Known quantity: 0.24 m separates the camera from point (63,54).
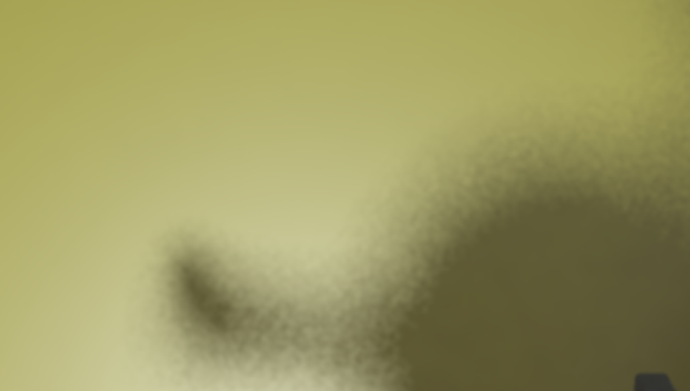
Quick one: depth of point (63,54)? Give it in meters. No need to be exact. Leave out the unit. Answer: 0.24
